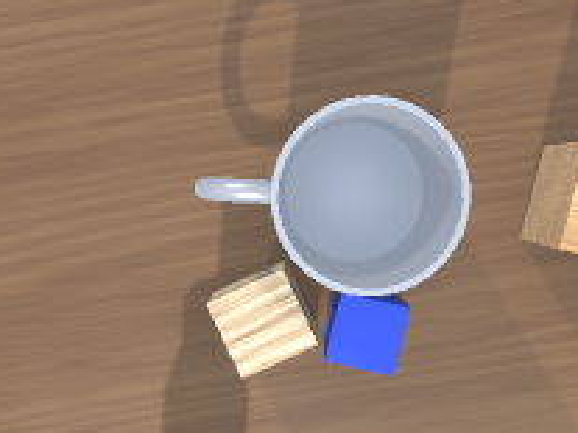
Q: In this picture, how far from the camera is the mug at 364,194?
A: 15.7 in
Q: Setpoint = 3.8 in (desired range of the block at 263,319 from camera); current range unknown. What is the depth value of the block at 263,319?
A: 14.4 in
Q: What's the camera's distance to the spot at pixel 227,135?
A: 15.9 in
